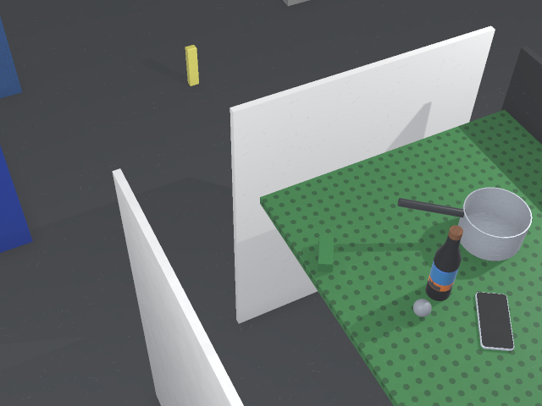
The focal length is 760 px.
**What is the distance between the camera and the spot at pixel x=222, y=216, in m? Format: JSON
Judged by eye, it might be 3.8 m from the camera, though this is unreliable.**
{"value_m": 3.1}

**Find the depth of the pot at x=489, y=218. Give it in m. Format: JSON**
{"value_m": 2.02}

